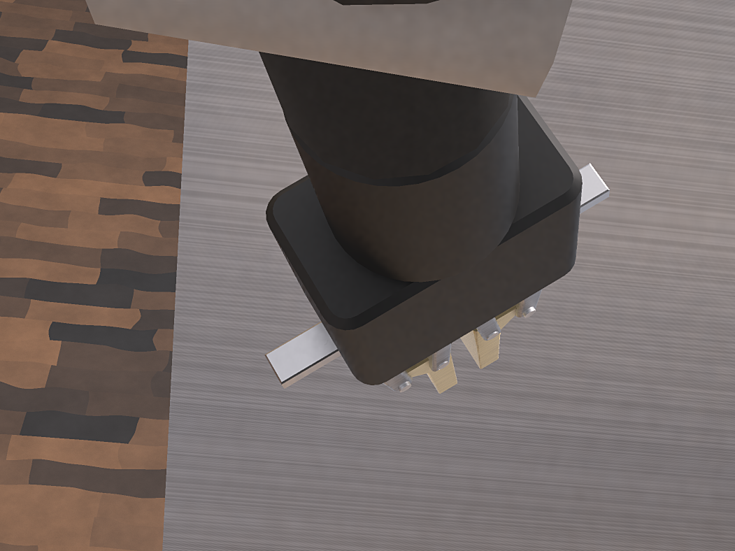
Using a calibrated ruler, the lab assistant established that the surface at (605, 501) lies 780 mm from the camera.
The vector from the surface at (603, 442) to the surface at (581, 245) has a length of 151 mm.
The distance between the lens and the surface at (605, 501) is 780 mm.
